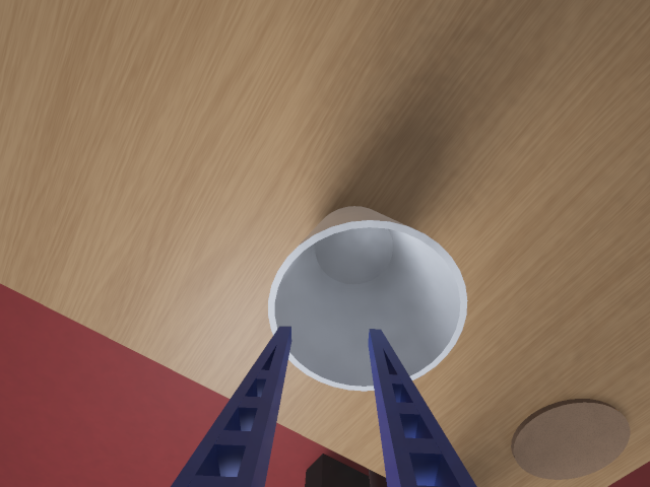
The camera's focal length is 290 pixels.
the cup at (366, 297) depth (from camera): 0.2 m.
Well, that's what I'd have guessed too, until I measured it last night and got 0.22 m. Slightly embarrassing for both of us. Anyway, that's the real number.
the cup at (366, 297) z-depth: 0.22 m.
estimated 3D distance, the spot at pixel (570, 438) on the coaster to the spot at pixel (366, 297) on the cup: 0.28 m.
